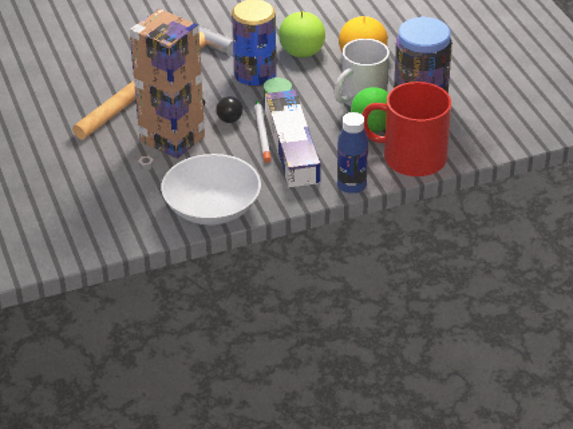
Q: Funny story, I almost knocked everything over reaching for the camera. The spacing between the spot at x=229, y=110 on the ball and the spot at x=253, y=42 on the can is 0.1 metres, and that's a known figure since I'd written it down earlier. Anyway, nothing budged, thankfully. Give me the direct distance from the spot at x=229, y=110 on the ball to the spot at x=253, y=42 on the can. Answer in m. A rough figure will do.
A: 0.1 metres
